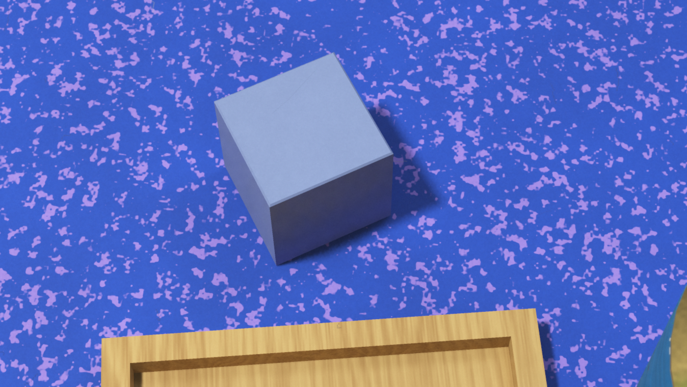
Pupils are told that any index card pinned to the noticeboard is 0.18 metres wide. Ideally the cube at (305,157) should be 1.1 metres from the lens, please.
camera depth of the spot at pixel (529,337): 0.365 metres
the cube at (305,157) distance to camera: 0.363 metres
